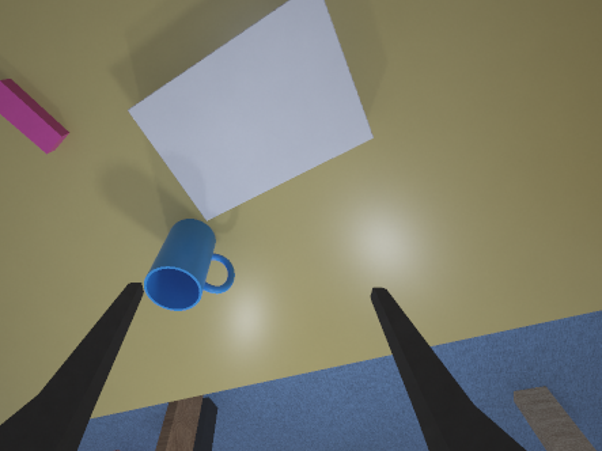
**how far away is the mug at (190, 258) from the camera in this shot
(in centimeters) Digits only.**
36.9

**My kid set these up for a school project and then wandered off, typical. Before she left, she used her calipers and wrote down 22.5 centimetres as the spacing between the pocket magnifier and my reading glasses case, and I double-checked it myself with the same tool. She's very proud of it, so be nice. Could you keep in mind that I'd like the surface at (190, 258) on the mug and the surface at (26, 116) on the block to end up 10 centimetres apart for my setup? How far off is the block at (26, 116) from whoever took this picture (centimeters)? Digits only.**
33.7

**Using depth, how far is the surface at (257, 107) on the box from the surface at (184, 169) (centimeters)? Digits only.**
10.8

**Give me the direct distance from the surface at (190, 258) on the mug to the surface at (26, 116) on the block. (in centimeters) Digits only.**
25.3

